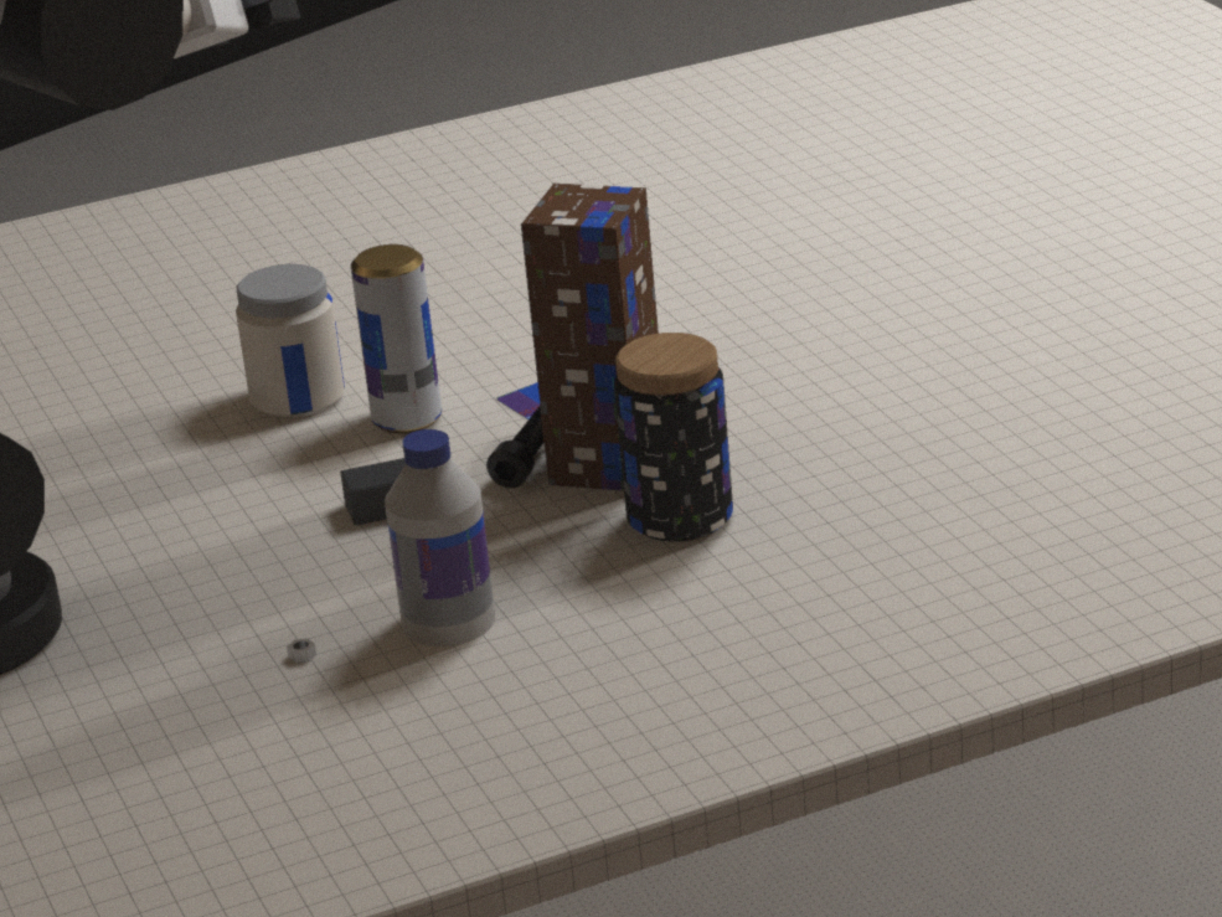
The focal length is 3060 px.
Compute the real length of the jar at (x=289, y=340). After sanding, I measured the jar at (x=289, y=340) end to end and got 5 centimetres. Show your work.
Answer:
Real size = 5.0 cm (as stated)
Answer: 5.0 cm
